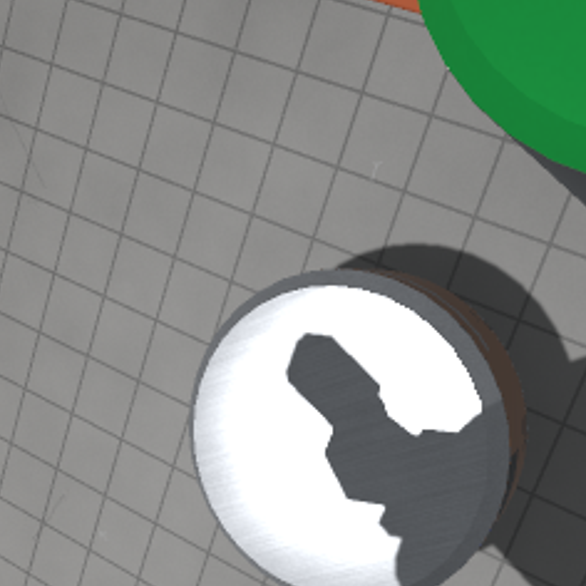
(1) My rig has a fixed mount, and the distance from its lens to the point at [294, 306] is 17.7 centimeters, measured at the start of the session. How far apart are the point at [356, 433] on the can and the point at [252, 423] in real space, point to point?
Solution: It comes to 2.5 centimeters.
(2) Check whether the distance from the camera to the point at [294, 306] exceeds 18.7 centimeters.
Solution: no
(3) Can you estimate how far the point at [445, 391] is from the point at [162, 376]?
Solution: I get 9.5 centimeters.
